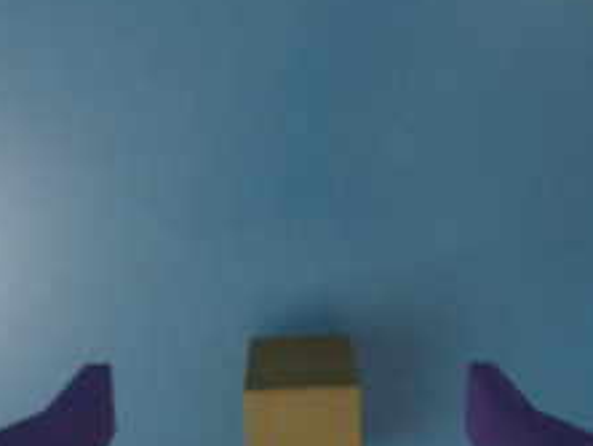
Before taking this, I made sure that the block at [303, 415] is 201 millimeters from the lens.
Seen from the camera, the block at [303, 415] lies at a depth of 201 millimeters.
